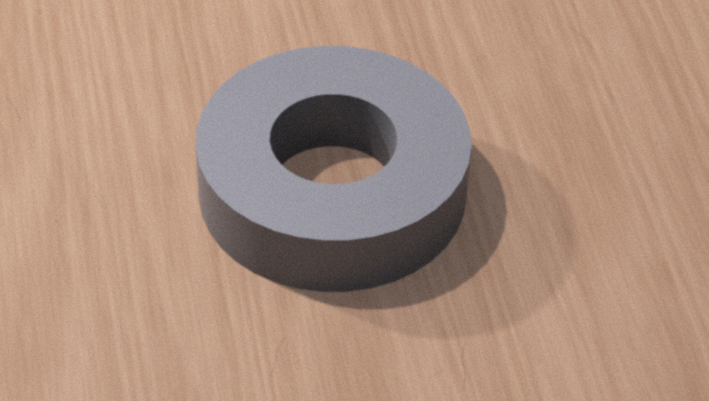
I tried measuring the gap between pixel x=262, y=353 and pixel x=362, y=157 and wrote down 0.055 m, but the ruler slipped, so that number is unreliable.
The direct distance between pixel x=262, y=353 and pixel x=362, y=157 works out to 0.07 m.
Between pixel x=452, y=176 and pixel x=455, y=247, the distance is 0.02 m.
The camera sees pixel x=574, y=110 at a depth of 0.499 m.
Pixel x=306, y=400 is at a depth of 0.43 m.
